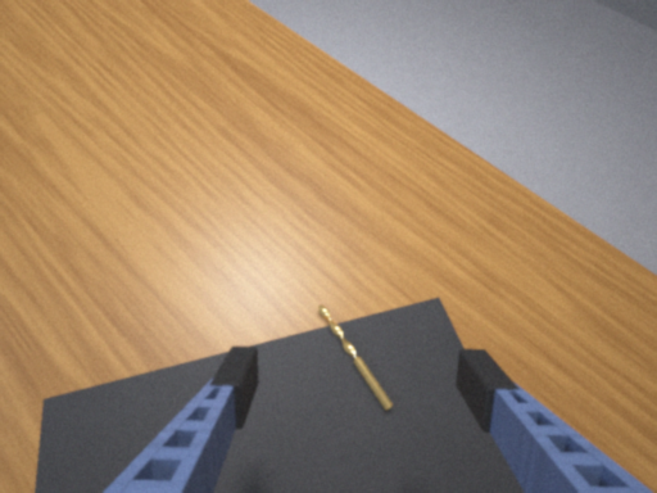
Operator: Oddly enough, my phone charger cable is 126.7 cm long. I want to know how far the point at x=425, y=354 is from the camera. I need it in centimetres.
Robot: The depth is 21.4 cm.
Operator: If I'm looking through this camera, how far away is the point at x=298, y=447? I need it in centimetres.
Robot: Around 17.6 cm.
